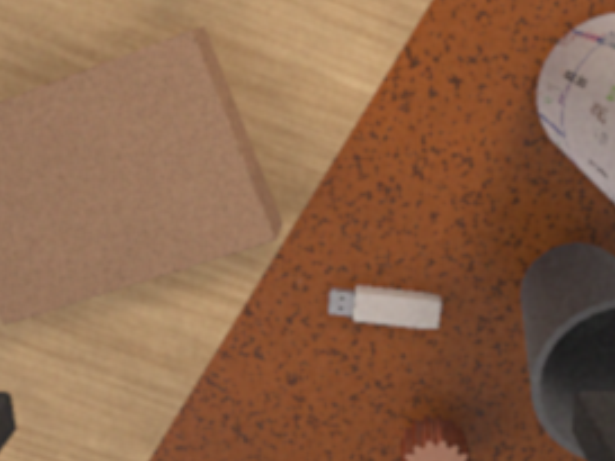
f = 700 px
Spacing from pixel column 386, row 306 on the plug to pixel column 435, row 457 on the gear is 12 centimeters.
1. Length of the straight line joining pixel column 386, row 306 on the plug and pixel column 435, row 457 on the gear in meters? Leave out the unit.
0.12
